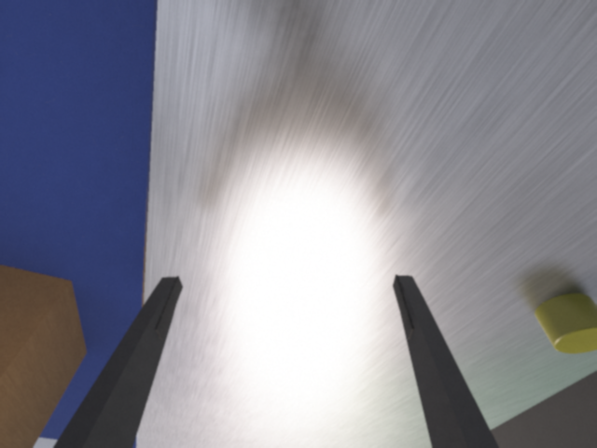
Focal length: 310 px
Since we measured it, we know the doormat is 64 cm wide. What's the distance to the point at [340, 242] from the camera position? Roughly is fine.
The camera is 18 cm from the point at [340, 242].
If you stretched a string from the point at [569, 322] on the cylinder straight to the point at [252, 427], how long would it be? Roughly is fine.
They're about 39 cm apart.
